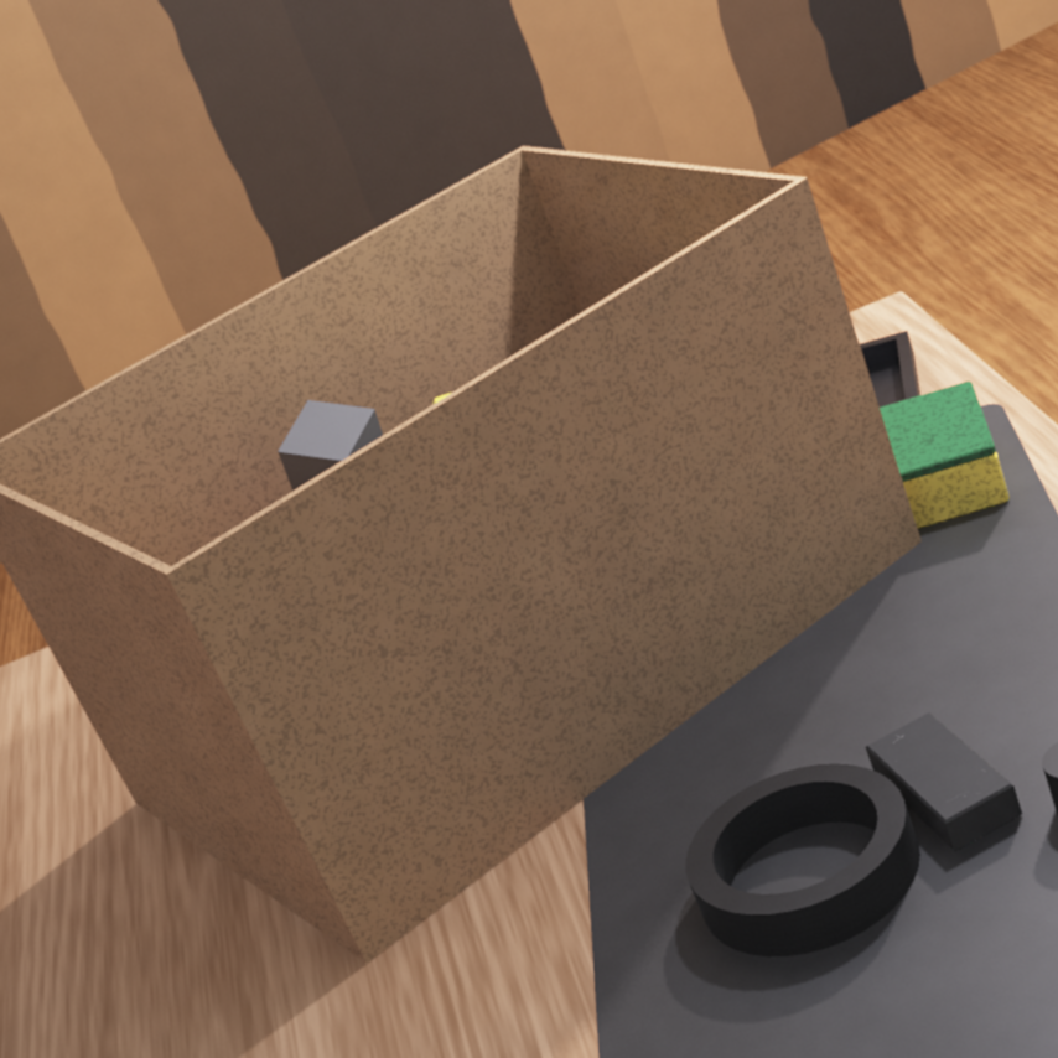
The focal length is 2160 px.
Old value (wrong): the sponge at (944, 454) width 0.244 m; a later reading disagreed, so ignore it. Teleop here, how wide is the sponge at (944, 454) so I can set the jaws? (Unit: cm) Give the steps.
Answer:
Distance from the camera ≈ 118.7 cm
Edges: (898, 468), (991, 440)
Size in the image = √((991 − 898)² + (468 − 440)²) = 97 px
Real size = distance from the camera × size in the image ÷ focal length = 118.7 × 97 ÷ 2160 = 5.3 cm
